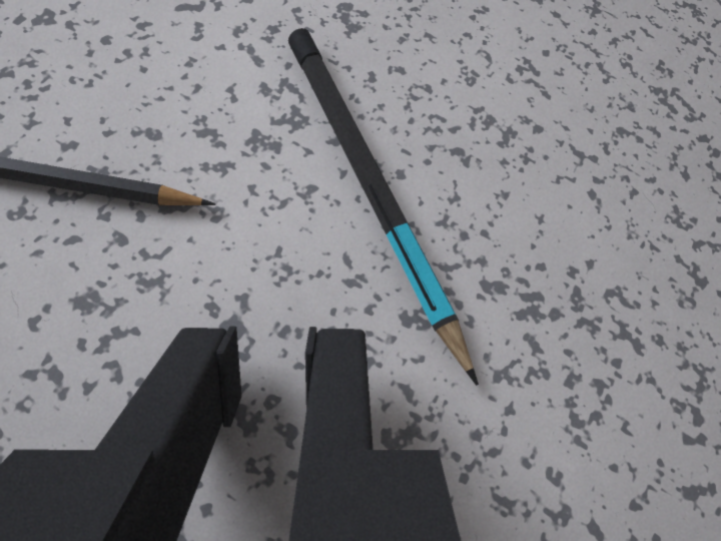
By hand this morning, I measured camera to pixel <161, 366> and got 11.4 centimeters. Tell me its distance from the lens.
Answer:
11.4 centimeters.
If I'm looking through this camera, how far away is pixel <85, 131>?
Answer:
17 centimeters.
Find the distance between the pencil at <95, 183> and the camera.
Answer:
15.5 centimeters.
